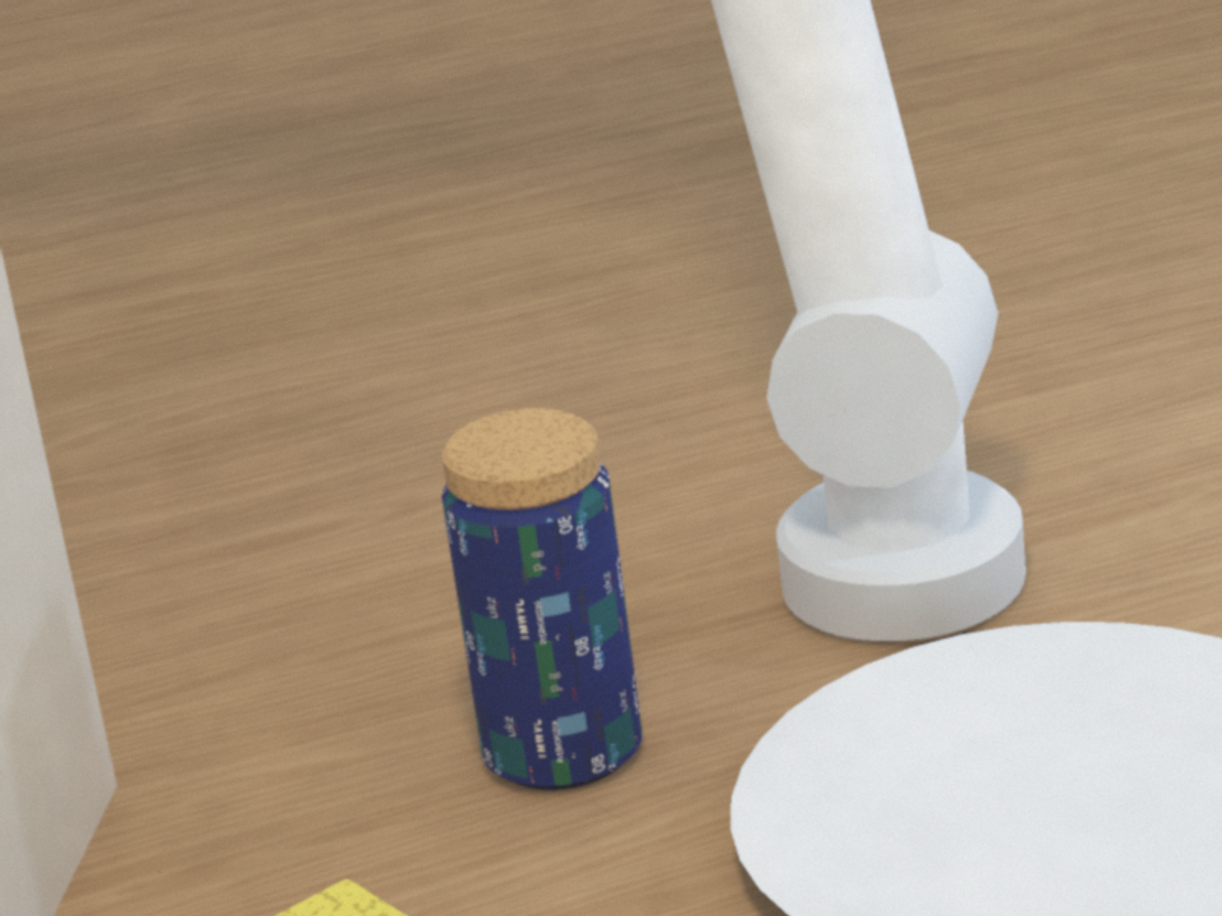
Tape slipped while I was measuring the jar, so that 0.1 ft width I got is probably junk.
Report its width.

Around 0.2 ft.

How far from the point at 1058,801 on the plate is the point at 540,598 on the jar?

Around 0.7 ft.

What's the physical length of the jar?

Around 0.5 ft.

